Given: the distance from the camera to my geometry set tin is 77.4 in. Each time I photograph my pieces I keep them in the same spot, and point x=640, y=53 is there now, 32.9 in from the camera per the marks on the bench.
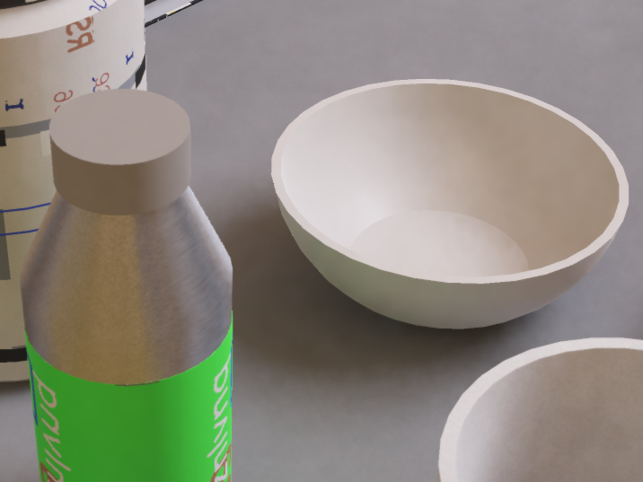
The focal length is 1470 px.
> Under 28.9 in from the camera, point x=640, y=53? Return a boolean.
false
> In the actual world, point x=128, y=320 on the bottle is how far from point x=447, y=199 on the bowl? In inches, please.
11.4
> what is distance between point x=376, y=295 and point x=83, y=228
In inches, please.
7.4
